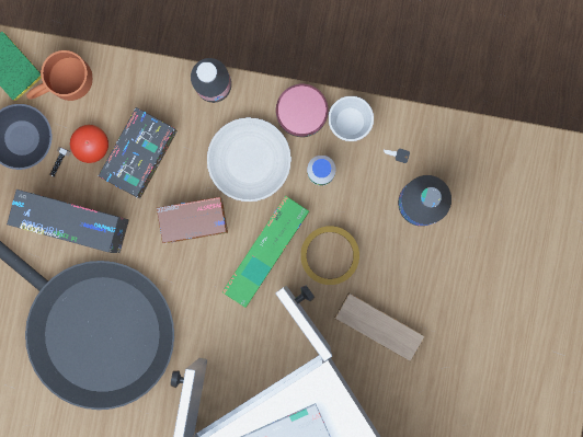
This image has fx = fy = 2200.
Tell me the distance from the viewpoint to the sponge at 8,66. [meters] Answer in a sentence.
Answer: The depth is 3.56 m.
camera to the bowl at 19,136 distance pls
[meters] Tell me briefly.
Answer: About 3.58 m from the camera.
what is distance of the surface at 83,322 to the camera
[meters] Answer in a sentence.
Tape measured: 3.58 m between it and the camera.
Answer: That's given as 3.58 m.
